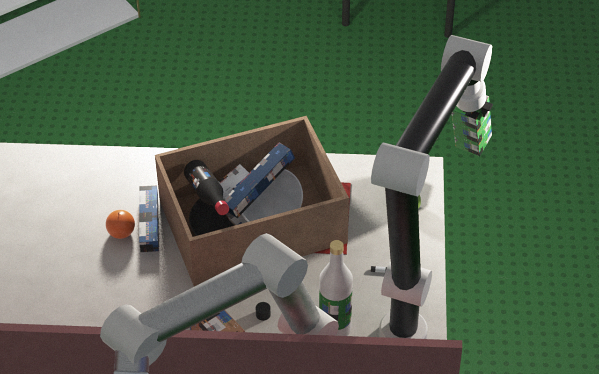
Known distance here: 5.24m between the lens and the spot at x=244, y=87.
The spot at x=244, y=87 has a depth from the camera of 5.24m.
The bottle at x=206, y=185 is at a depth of 3.57m.
